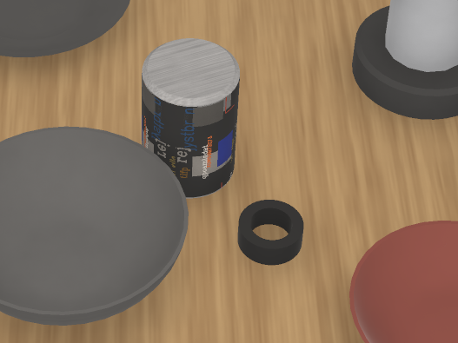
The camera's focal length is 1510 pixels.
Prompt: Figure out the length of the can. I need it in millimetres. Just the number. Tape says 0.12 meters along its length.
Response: 120

